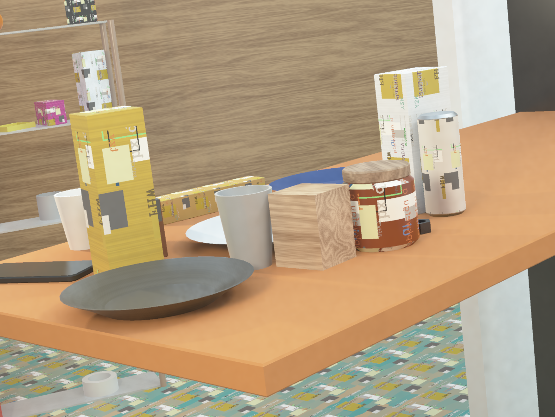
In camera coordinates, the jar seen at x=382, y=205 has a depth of 121.7 cm.
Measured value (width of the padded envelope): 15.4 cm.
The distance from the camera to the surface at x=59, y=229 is 435.6 cm.
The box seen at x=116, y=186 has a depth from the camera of 120.6 cm.
